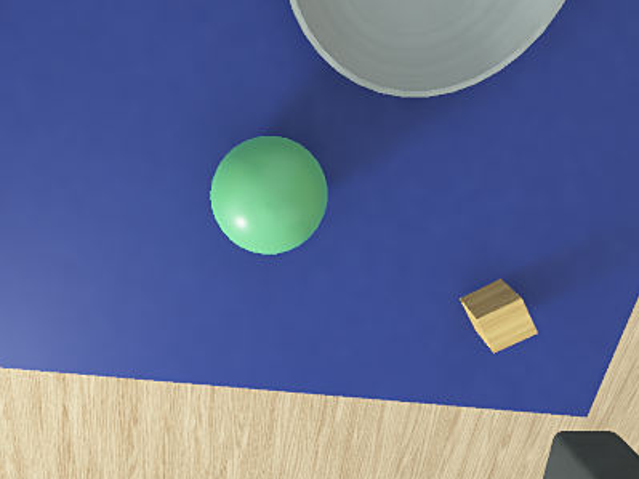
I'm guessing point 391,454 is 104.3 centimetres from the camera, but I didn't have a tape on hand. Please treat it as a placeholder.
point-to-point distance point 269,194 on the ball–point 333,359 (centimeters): 16.3
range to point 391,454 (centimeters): 123.7
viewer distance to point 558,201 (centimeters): 34.6
